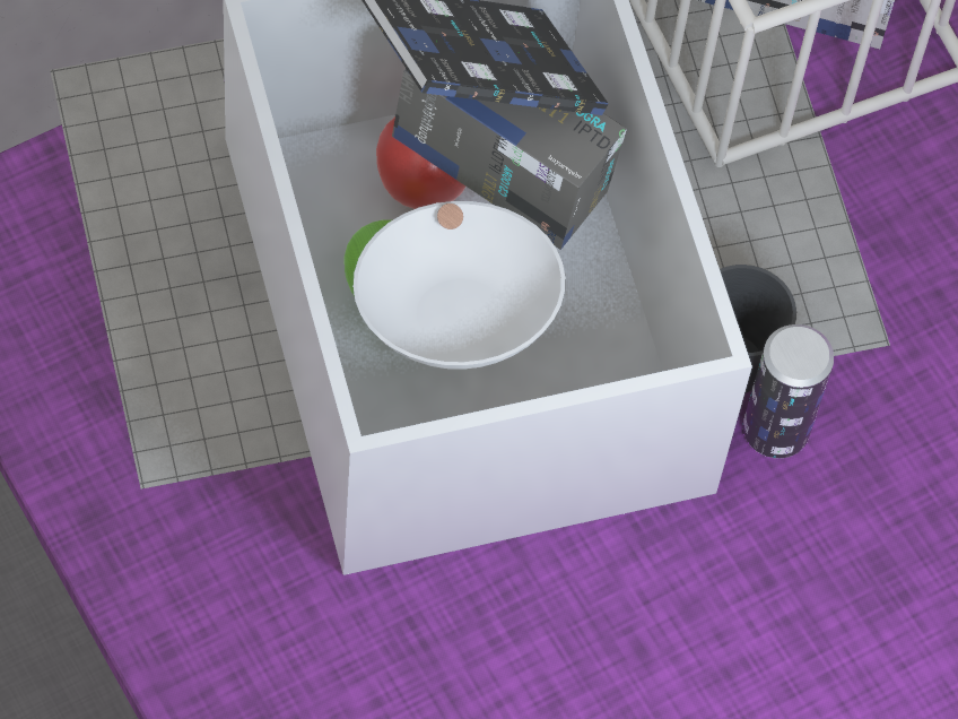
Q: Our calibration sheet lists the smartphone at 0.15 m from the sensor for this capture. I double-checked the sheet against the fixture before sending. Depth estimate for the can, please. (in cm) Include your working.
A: Real span ≈ 5.2 cm
Opposite edges: (754, 381), (820, 401)
Apparent span = √((820 - 754)² + (401 - 381)²) = 69 px
Focal length ≈ 3490 px
Depth = focal length · real span / apparent span = 3490 · 5.2 / 69 = 263.0 cm
